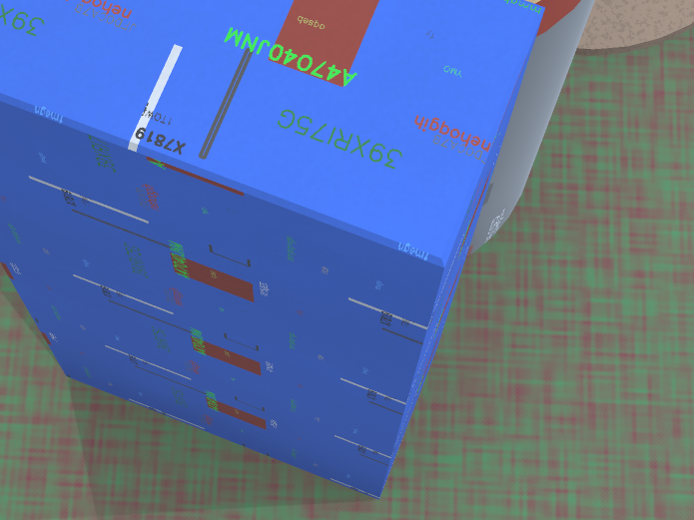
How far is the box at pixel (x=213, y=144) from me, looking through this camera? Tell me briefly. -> Roughly 21.6 cm.
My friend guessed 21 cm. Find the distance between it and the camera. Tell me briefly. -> 21.6 cm or so.
